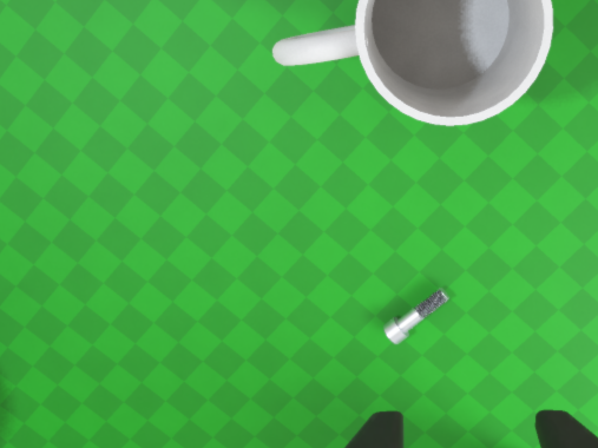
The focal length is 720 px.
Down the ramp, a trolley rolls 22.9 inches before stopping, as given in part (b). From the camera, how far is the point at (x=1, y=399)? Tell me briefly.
The depth is 16.6 inches.
